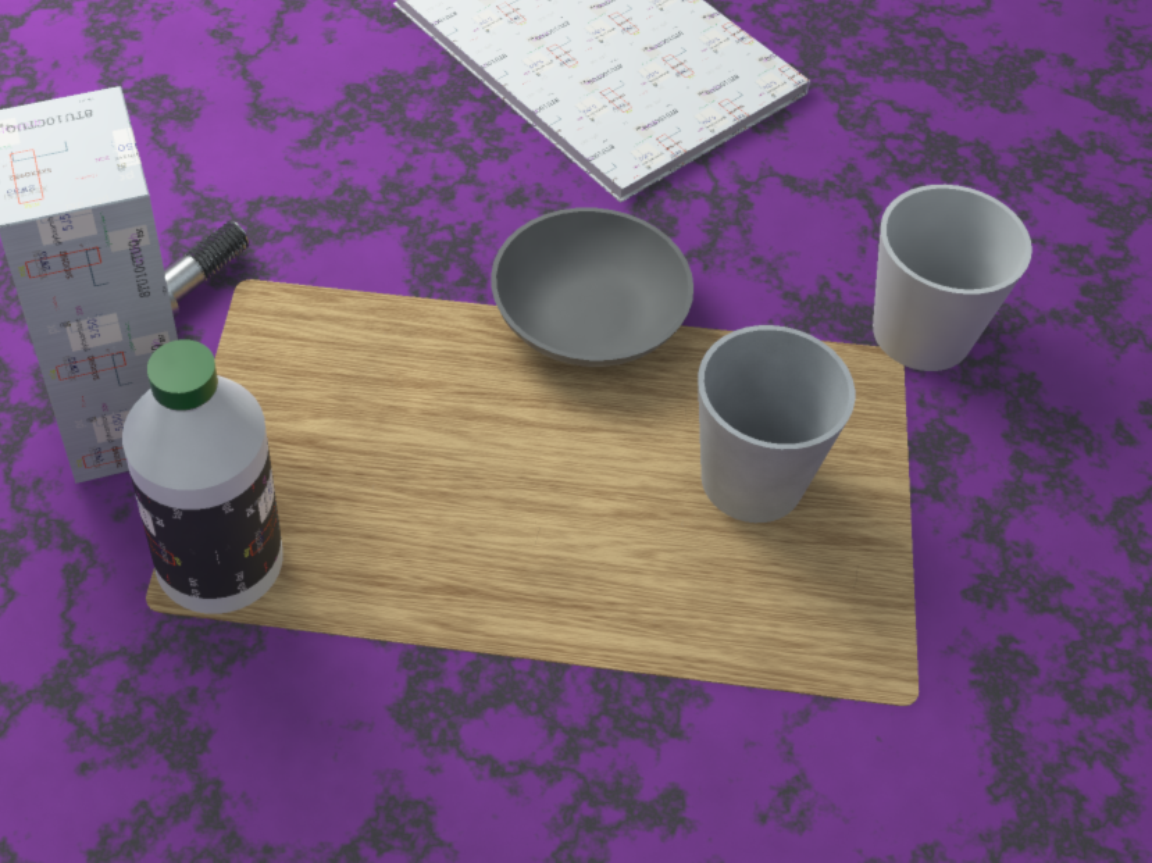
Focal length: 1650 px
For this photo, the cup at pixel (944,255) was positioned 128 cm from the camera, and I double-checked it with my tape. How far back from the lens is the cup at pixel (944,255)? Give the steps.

Depth = 128.0 cm (your figure)
So the depth is 128.0 cm.
